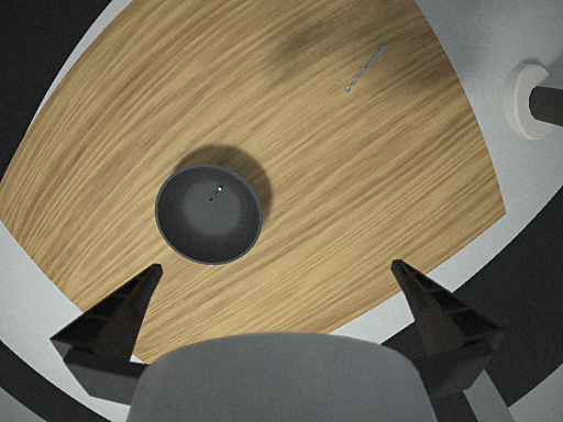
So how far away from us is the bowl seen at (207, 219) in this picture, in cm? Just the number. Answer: 28.2
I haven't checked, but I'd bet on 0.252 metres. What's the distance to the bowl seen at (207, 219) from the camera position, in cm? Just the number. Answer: 28.2
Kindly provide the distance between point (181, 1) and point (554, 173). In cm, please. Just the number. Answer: 49.4
